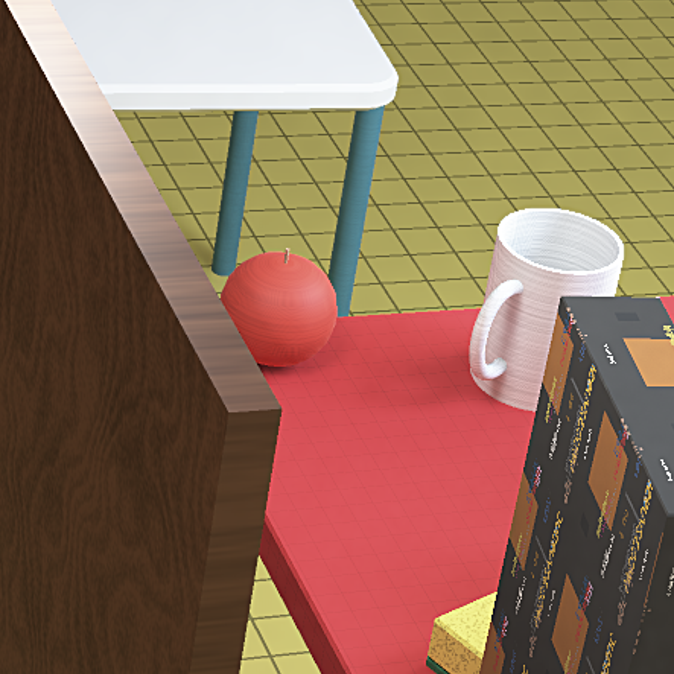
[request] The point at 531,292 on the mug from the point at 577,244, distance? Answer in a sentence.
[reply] Between the point at 531,292 on the mug and the point at 577,244, the distance is 0.08 m.
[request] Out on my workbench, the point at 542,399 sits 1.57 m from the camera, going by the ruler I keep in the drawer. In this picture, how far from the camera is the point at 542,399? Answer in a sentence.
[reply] The distance between the lens and the point at 542,399 is 1.57 m.
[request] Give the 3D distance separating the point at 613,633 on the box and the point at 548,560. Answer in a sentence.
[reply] The distance from the point at 613,633 on the box to the point at 548,560 is 0.11 m.
